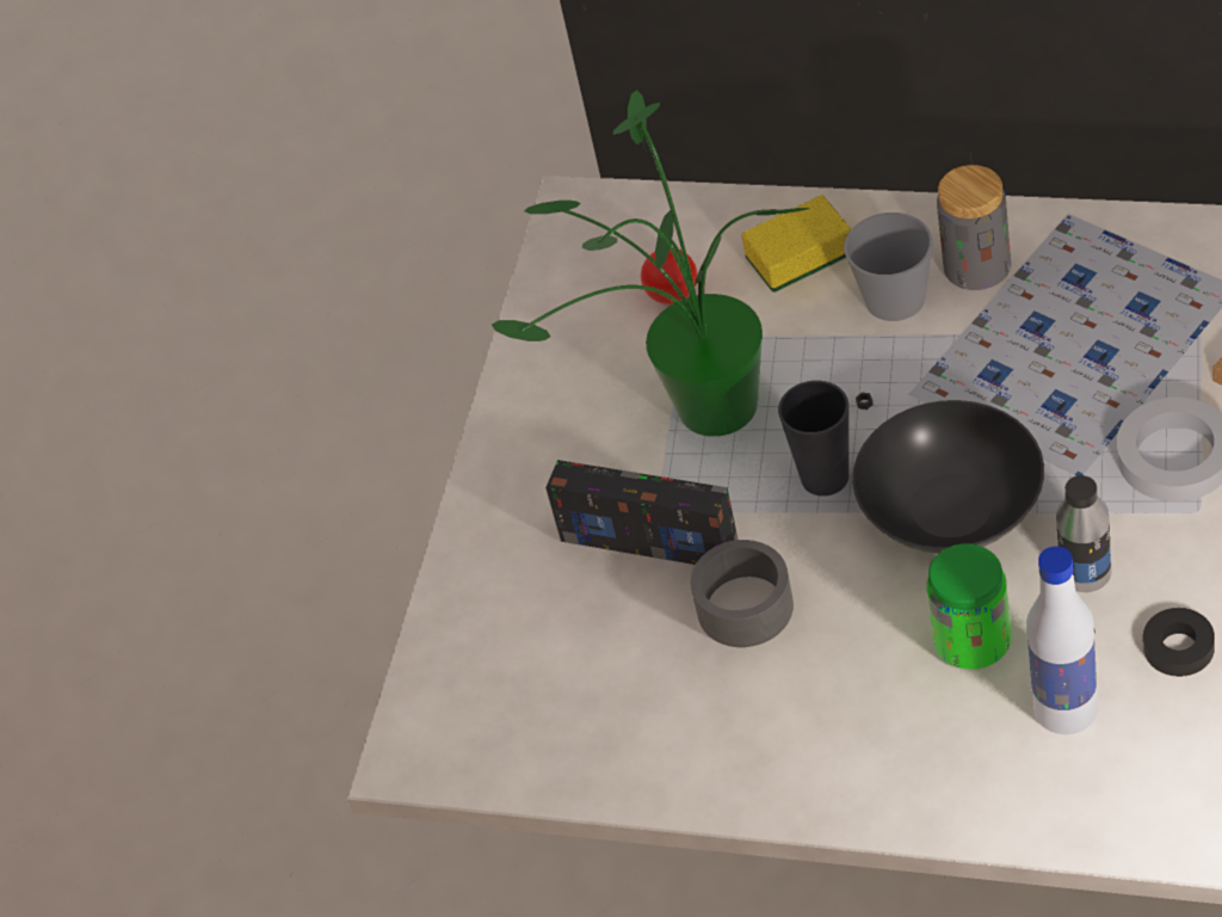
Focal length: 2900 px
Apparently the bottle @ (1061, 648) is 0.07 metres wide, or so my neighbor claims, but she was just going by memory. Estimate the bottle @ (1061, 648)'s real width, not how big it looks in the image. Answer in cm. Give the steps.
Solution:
Depth ~ 261.2 cm
Edge pixels: (1027, 642), (1094, 638)
Apparent size = sqrt((1094 - 1027)**2 + (642 - 638)**2) = 67 px
Physical size = depth * apparent size / focal length = 261.2 * 67 / 2900 = 6.0 cm
